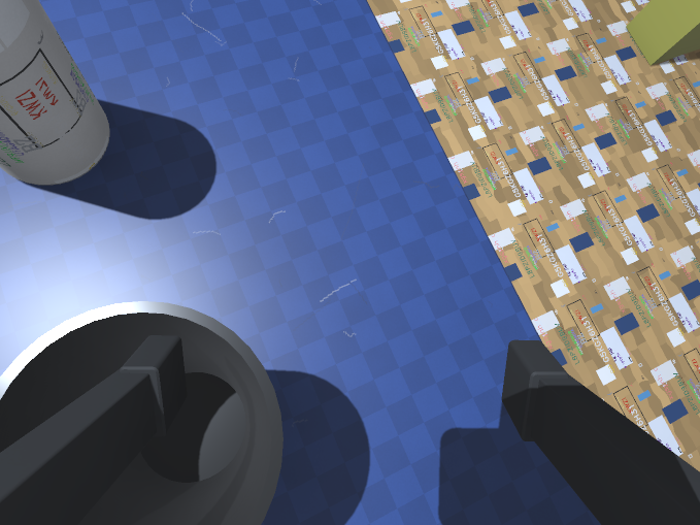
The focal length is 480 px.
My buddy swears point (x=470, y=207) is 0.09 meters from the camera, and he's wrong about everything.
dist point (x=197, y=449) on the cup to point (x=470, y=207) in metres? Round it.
0.18 meters.
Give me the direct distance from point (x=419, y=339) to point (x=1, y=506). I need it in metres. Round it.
0.18 meters.
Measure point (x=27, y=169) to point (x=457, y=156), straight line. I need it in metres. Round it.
0.93 meters.
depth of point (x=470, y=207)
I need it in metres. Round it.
0.26 meters.
